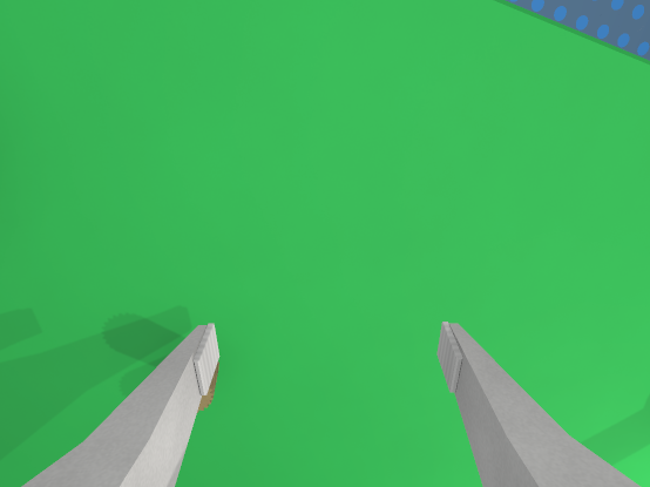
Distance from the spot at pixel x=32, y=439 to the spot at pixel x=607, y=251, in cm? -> About 33.2 cm apart.
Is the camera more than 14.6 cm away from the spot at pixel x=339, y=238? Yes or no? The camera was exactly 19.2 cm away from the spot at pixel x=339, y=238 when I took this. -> yes
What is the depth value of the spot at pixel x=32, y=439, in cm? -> The camera is 22.6 cm from the spot at pixel x=32, y=439.
